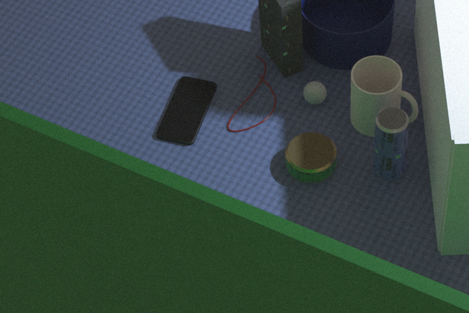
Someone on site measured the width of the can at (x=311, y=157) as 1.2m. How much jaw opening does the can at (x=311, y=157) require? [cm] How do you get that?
1.2m can't be right, so I'll go by the picture.
Distance ~ 207.8 cm
Edge pixels: (285, 157), (336, 157)
Apparent span = 336 - 285 = 51 px
Focal length ~ 1270 px
Real span = distance * apparent span / focal length = 207.8 * 51 / 1270 = 8.3 cm
